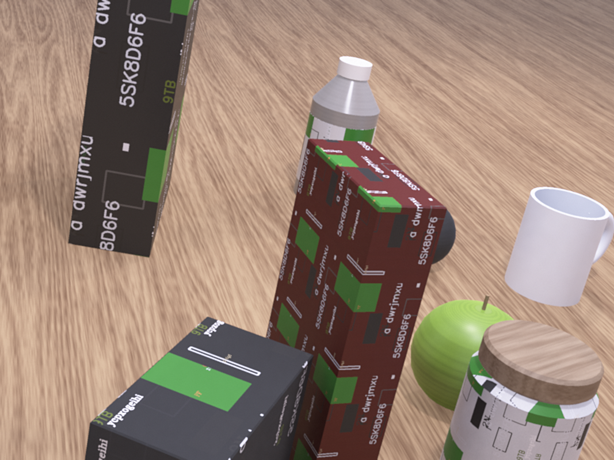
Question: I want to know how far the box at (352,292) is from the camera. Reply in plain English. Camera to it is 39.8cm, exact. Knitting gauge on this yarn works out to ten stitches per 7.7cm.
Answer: The answer is 39.8cm.

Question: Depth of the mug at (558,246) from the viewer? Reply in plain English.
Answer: That's 64.8cm.

